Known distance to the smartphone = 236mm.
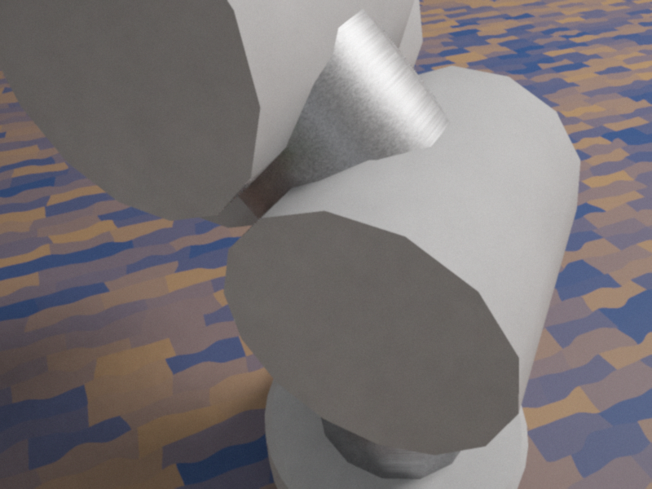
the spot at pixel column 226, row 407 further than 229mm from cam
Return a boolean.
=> True
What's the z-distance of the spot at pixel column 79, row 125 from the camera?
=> I'd say 185mm.
